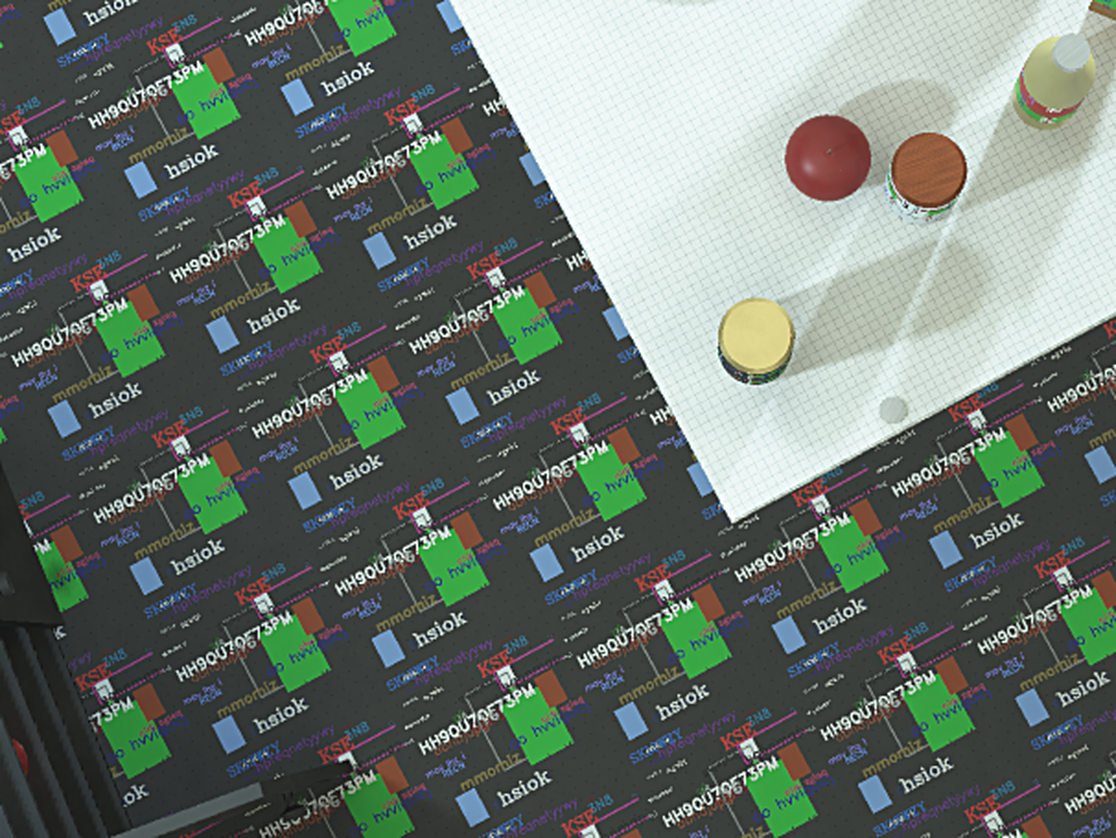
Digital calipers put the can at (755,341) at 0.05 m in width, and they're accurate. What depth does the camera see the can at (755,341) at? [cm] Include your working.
Real span ~ 5.0 cm (given)
Edge pixels: (719, 340), (794, 340)
Span in the image = 794 - 719 = 75 px
Focal length ~ 3450 px
Distance = focal length * real span / span in the image = 3450 * 5.0 / 75 = 230.0 cm
